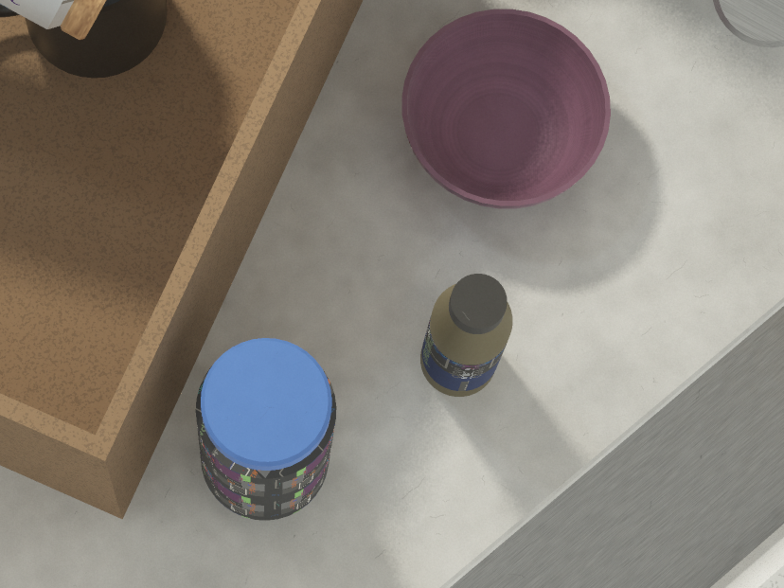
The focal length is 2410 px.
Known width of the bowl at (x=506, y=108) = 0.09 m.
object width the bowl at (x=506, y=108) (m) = 0.09
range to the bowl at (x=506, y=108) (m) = 1.08
